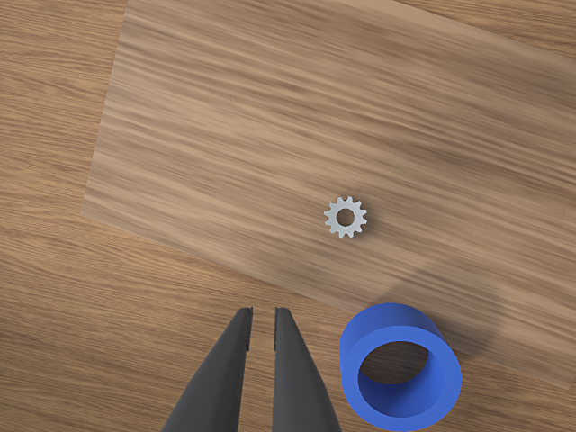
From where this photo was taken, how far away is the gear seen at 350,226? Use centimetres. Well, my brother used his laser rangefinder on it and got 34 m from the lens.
That 34 m doesn't fit this picture. I'd estimate 34 cm.

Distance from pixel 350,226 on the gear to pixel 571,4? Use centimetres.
I'd say 26.4 cm.

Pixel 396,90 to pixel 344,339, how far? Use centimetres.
It's about 24.1 cm.

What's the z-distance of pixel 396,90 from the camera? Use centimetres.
Pixel 396,90 sits about 32.4 cm away.

